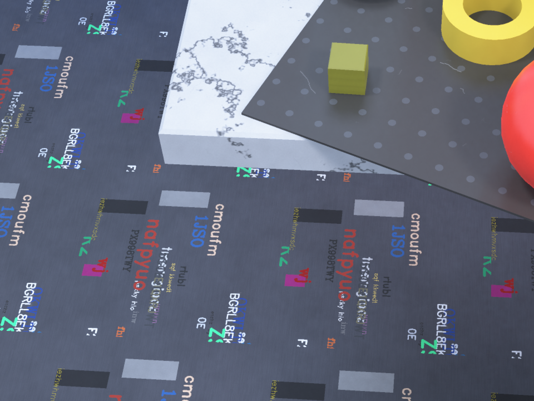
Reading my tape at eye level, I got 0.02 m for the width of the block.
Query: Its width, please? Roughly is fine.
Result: 0.02 m
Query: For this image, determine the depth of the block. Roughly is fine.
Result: ~0.6 m
